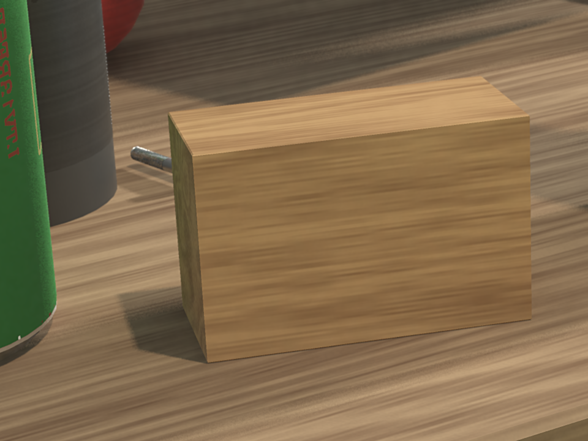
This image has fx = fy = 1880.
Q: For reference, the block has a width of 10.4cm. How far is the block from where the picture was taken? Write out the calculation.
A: Real size ≈ 10.4 cm (given)
Endpoints: (178, 238), (530, 197)
Size in the image = sqrt((530 - 178)^2 + (238 - 197)^2) = 354 px
Depth = focal length * real size / size in the image = 1880 * 10.4 / 354 = 55.2 cm
